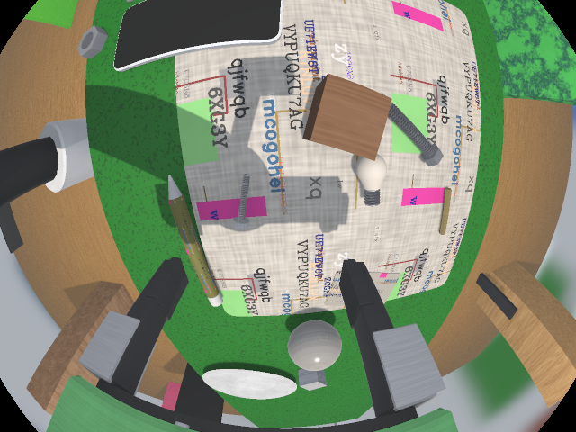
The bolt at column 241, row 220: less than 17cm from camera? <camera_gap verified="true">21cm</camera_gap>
No.
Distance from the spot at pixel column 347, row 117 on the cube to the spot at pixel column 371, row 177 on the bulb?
6.6cm.
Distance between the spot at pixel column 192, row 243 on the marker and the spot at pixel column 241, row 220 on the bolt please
6.6cm.
